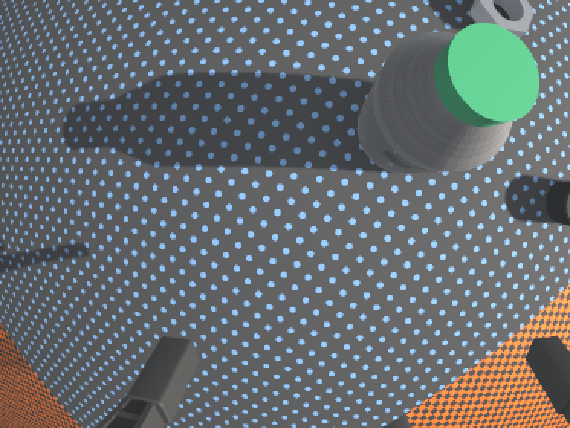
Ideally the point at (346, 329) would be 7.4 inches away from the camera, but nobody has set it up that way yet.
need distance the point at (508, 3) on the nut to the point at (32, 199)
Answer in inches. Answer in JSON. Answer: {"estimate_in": 15.9}
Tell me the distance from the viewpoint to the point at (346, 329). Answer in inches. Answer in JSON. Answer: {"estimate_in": 8.5}
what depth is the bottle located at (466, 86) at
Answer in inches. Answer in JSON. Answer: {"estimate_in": 3}
